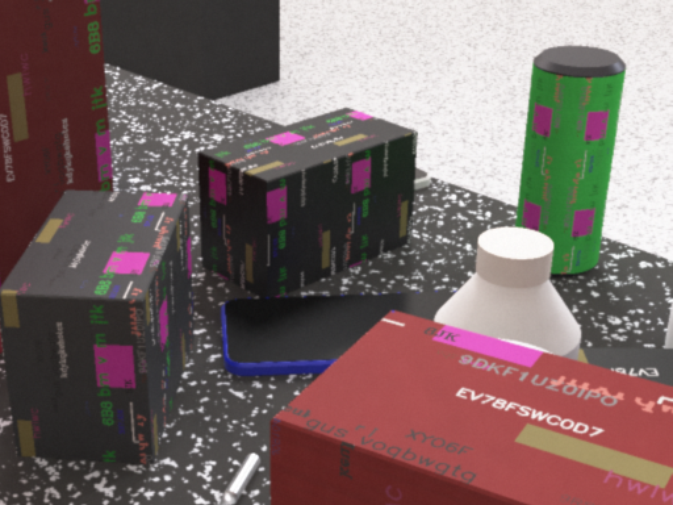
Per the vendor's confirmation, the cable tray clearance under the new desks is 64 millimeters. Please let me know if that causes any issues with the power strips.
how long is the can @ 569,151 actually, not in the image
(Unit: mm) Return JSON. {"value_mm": 139}
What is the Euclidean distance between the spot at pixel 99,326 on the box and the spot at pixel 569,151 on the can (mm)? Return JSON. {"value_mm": 316}
